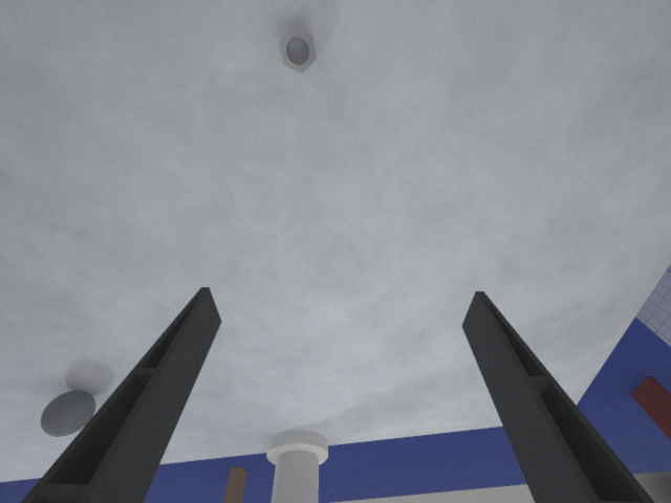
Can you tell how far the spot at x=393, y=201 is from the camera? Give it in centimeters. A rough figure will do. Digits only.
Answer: 19
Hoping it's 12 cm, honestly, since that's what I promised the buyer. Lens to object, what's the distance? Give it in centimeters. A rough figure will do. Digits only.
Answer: 19
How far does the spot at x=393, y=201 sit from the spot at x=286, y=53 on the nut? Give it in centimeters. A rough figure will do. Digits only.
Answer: 11
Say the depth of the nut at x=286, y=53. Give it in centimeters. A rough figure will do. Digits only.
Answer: 13
